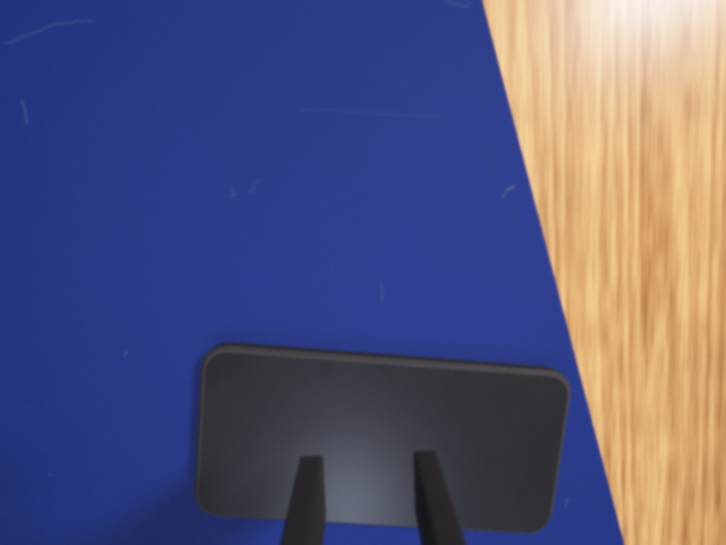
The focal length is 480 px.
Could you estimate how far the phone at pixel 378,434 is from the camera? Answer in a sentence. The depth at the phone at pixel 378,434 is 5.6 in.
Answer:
I'll go with the given 5.6 in.
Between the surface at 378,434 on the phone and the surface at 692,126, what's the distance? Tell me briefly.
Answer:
5.1 in
